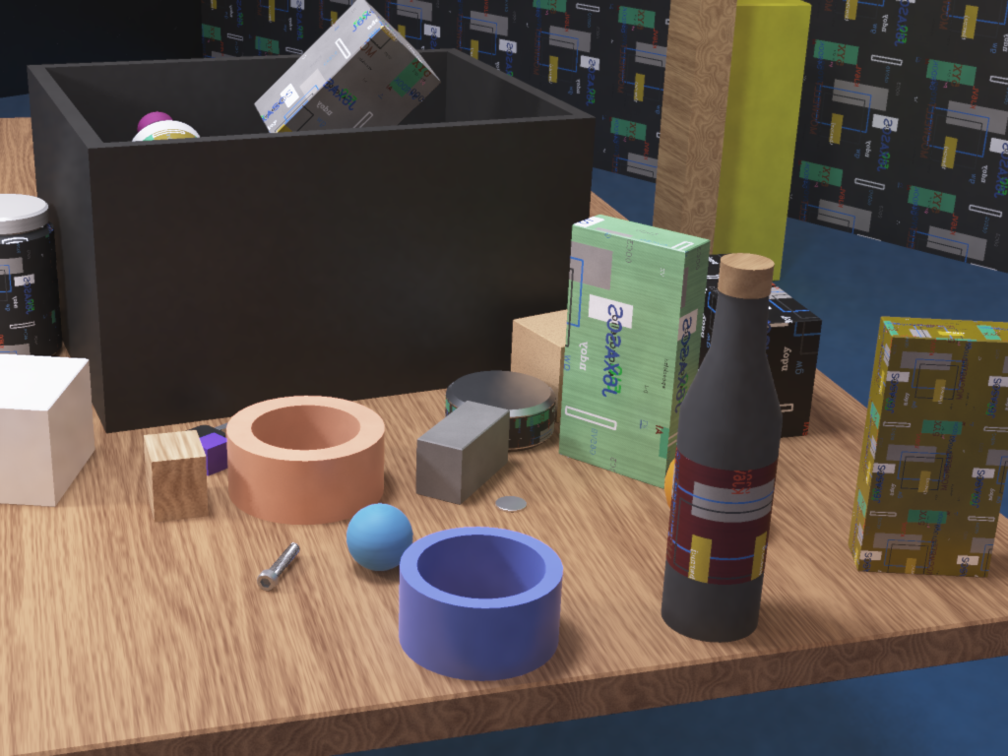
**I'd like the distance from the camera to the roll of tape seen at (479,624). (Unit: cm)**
85.7 centimeters

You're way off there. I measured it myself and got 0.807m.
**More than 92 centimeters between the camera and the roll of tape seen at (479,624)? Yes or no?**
No

